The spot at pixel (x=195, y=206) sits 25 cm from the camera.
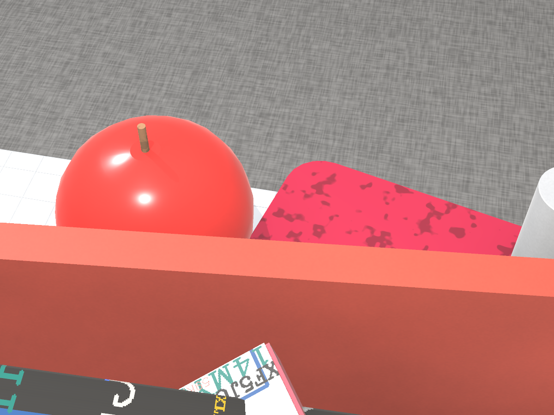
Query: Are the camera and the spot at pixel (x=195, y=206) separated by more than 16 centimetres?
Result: yep
